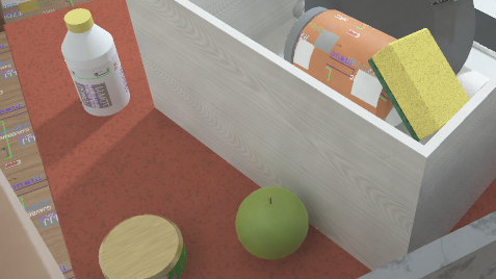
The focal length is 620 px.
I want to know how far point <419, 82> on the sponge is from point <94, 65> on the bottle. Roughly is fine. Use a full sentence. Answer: The segment joining point <419, 82> on the sponge and point <94, 65> on the bottle has a length of 41 cm.
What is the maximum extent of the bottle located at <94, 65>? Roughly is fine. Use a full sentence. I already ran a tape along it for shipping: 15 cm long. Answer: The overall length of the bottle located at <94, 65> works out to 15 cm.
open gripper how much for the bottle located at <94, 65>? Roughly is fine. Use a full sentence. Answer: The width across the bottle located at <94, 65> works out to 6 cm.
